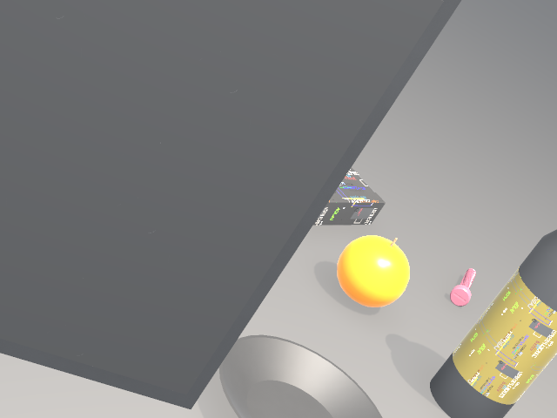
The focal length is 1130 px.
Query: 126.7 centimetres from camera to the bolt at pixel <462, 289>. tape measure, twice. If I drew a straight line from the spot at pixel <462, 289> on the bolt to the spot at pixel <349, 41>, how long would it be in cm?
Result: roughly 69.7 cm
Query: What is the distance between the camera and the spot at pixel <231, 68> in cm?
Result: roughly 61.4 cm
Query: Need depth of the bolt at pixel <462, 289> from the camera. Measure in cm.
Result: 126.7 cm
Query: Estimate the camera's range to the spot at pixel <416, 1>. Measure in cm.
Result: roughly 60.9 cm
